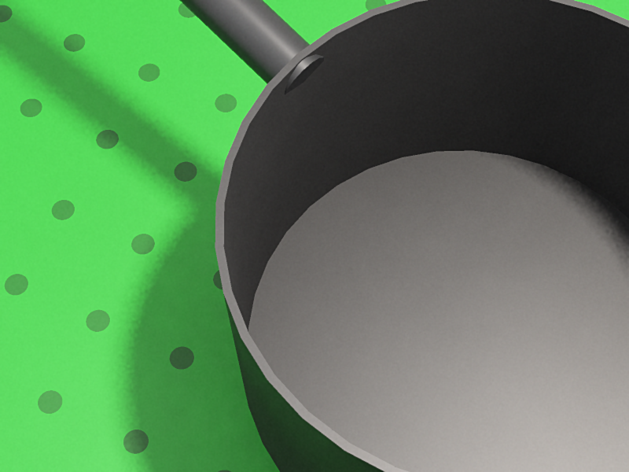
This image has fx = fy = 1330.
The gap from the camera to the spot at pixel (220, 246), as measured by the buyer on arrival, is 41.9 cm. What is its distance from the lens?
41.9 cm
